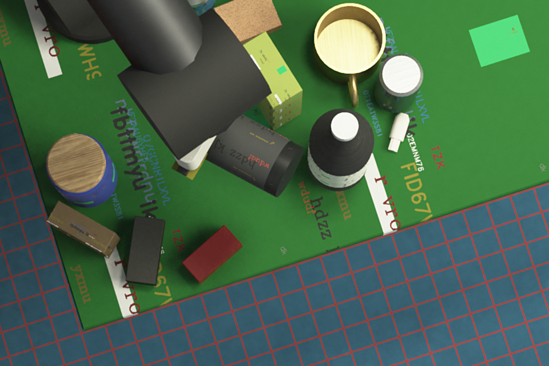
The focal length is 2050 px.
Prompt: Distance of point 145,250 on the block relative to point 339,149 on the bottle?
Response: about 0.33 m

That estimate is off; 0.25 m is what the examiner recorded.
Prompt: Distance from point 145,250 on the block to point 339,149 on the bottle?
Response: 0.25 m

